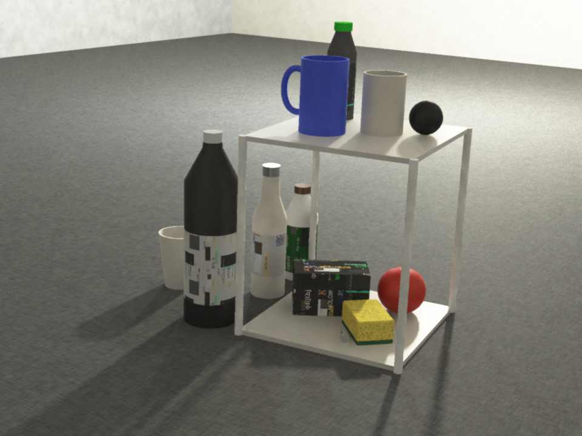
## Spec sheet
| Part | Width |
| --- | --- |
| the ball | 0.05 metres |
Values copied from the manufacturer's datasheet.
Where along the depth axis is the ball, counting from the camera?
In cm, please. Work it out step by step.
Real size ≈ 5.0 cm, as given
Opposite edges: (413, 129), (438, 105)
Size in the image = √((438 - 413)² + (129 - 105)²) = 35 px
Focal length ≈ 930 px
Depth = focal length × real size / size in the image = 930 × 5.0 / 35 = 132.9 cm
